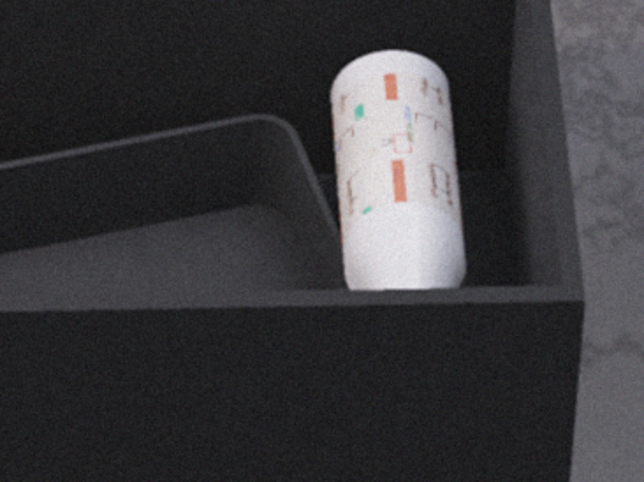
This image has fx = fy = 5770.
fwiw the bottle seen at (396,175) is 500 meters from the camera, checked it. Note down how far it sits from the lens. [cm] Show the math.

500 meters can't be right, so I'll go by the picture.
Physical size ~ 5.5 cm
Edges: (338, 176), (454, 166)
Apparent size = sqrt((454 - 338)**2 + (176 - 166)**2) = 116 px
Depth = focal length * physical size / apparent size = 5770 * 5.5 / 116 = 273.6 cm
